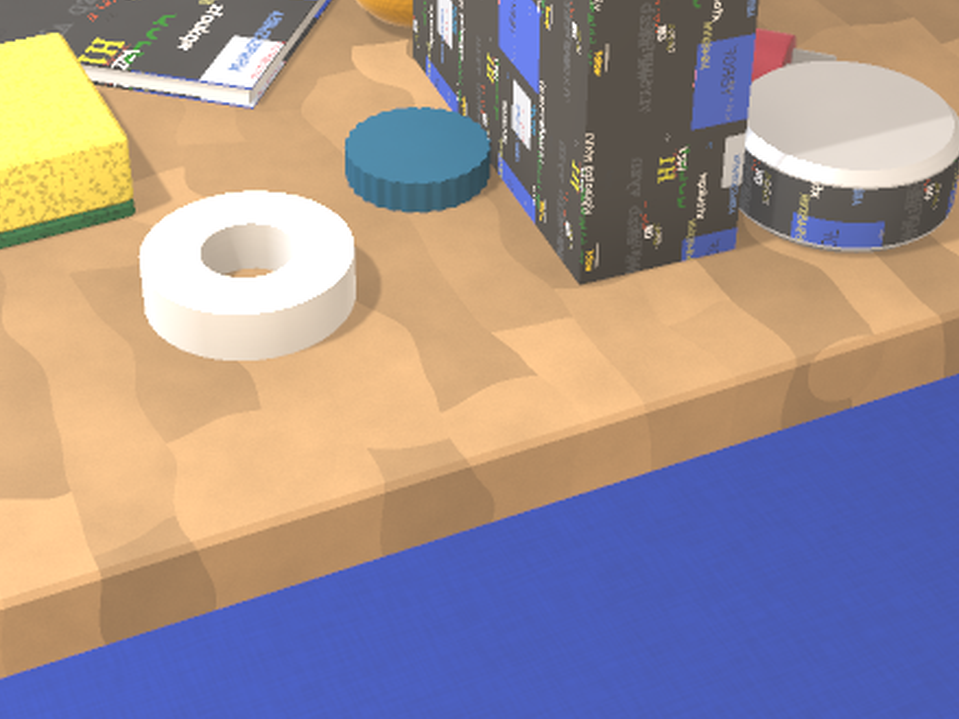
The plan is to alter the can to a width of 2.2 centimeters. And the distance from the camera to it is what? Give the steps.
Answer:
True size ≈ 7.5 cm
Edge pixels: (744, 147), (958, 167)
Size in the image = √((958 - 744)² + (167 - 147)²) = 215 px
Focal length ≈ 1930 px
Distance from the camera = focal length · true size / size in the image = 1930 · 7.5 / 215 = 67.3 cm
